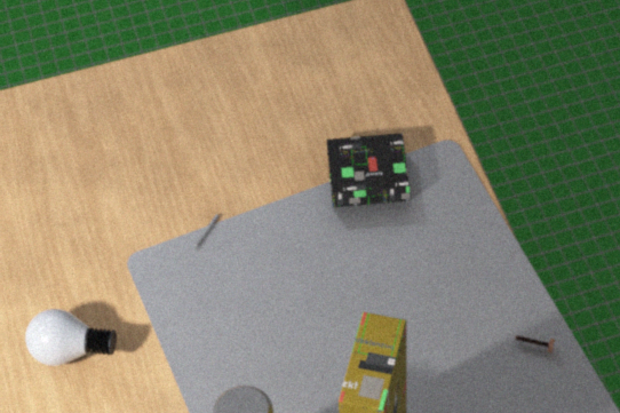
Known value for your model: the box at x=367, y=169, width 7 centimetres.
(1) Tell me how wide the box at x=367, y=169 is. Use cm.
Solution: 7 centimetres
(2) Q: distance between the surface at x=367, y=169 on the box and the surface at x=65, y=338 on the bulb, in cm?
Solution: 31 centimetres
